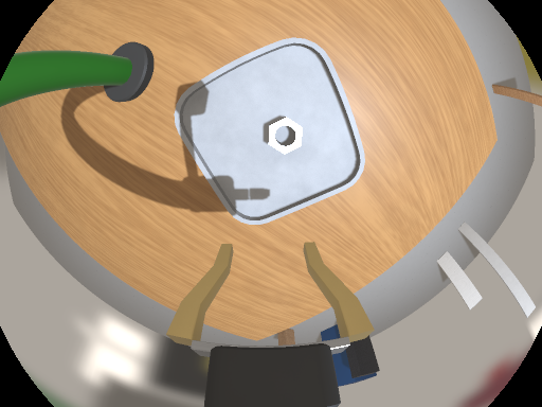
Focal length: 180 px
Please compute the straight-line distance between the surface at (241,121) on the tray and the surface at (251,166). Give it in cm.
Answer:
~6.2 centimeters
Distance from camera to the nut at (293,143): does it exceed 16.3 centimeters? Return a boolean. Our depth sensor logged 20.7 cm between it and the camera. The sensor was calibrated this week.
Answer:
true
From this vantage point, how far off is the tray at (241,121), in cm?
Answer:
~21.1 centimeters
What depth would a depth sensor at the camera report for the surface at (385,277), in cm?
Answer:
~180.2 centimeters
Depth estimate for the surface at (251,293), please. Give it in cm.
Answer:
~38.5 centimeters
